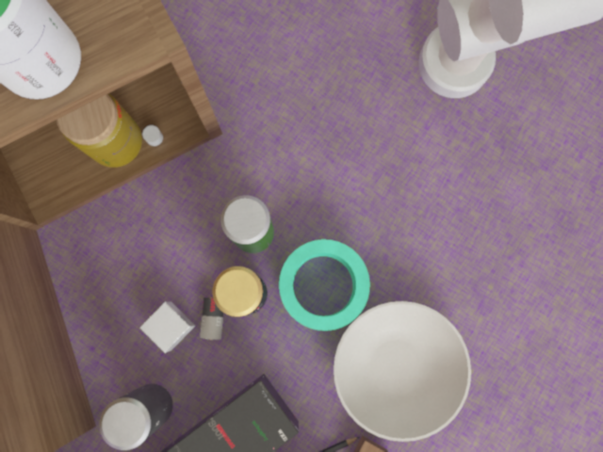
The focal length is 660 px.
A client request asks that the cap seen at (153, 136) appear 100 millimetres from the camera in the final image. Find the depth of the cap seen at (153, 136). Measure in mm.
818 millimetres

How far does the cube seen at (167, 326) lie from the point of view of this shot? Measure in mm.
783 millimetres

